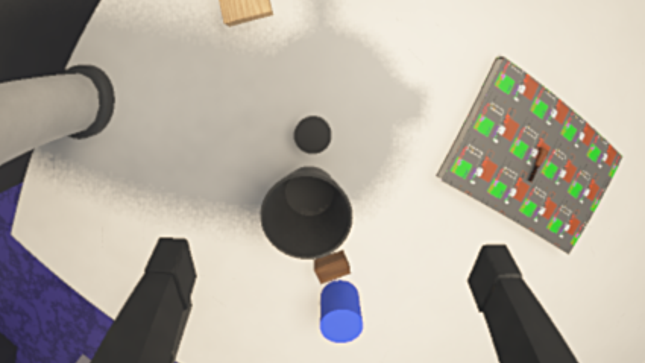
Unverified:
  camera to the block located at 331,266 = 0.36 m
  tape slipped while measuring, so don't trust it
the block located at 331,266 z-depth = 0.398 m
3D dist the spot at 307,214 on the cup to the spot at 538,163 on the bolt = 0.27 m
